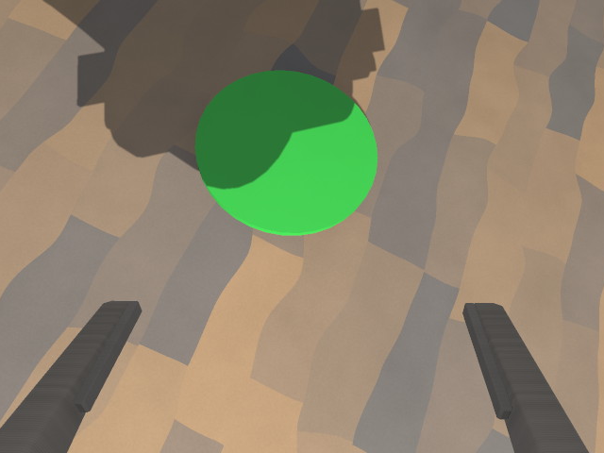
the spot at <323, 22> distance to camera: 0.229 meters.
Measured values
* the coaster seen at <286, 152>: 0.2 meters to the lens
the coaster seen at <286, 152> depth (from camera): 0.2 meters.
